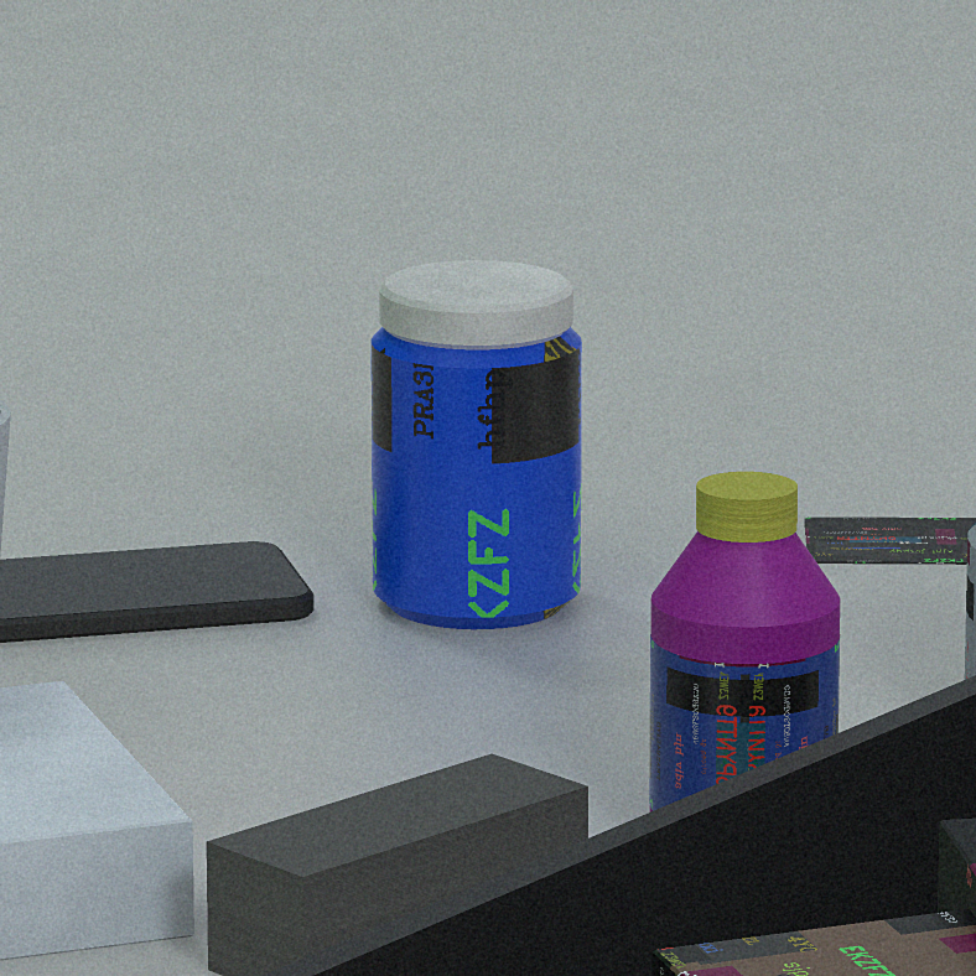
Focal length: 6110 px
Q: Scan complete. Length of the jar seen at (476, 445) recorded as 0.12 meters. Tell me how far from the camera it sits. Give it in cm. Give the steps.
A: Real size = 12.0 cm (from the question)
Endpoints: (476, 260), (476, 628)
Apparent size = 628 - 260 = 368 px
Depth = focal length * real size / apparent size = 6110 * 12.0 / 368 = 199.2 cm
